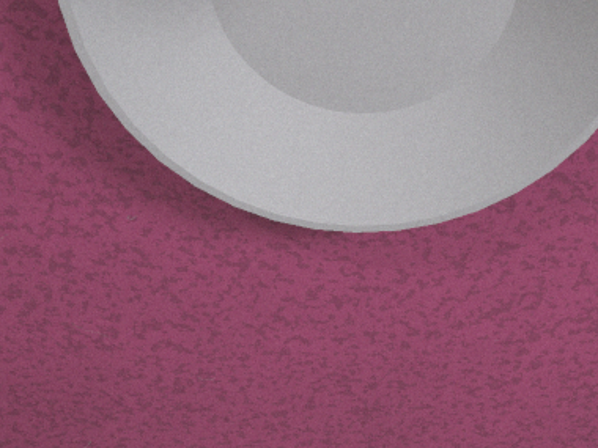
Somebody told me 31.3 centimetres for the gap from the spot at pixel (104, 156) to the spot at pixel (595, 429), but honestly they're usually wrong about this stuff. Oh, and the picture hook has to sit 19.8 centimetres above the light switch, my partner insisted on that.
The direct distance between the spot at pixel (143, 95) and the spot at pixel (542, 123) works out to 12.1 centimetres.
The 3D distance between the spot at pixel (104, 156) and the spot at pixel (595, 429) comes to 27.8 centimetres.
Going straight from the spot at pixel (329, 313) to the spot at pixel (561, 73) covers 14.7 centimetres.
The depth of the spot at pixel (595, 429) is 34.8 centimetres.
